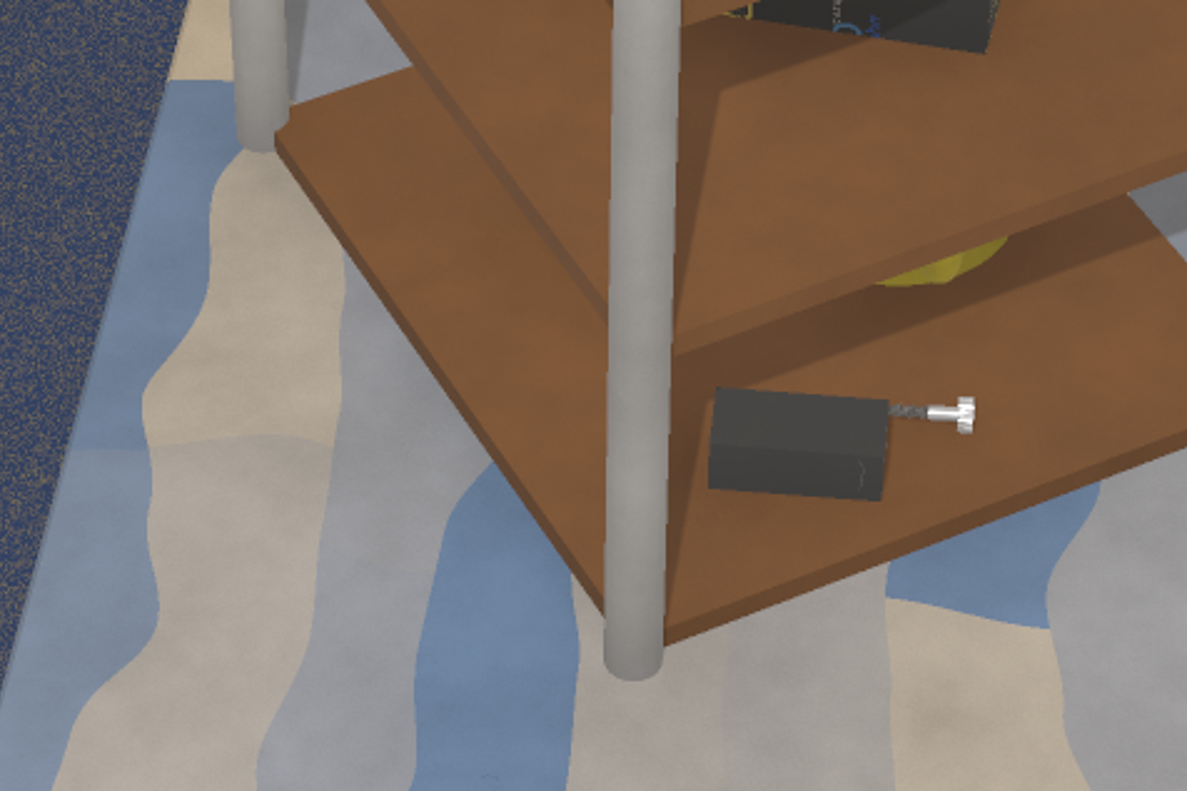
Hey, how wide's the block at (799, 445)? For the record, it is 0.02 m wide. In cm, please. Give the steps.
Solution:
Physical span = 2.0 cm (from the question)
So the width is 2.0 cm.
